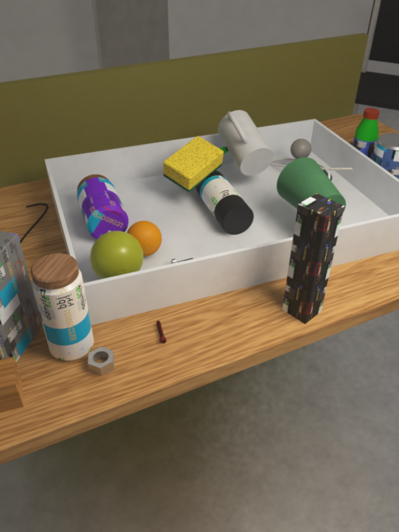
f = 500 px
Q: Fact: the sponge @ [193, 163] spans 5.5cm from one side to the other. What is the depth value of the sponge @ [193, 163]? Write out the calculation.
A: Real size = 5.5 cm (given)
Endpoints: (181, 148), (205, 178)
Size in pixels = sqrt((205 - 181)**2 + (178 - 148)**2) = 38 px
Distance = focal length * real size / size in pixels = 500 * 5.5 / 38 = 72.4 cm
